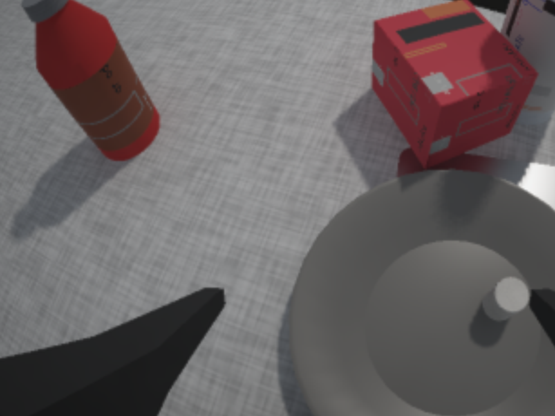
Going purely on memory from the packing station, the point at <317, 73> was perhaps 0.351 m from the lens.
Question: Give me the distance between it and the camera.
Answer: 0.324 m

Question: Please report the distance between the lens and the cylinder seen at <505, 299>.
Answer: 0.193 m

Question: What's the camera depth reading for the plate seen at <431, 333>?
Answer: 0.217 m

